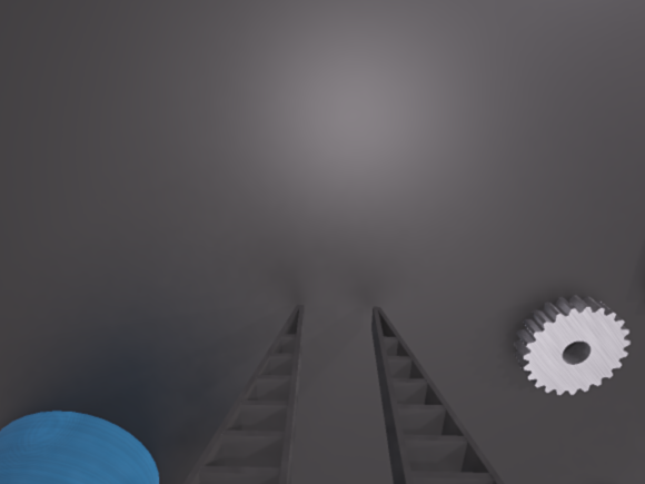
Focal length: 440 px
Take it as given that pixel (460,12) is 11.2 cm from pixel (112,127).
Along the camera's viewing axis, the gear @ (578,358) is 17 cm out.
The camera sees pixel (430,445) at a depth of 10.3 cm.
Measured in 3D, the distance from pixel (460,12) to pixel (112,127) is 11.2 cm.
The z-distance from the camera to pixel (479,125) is 14.2 cm.
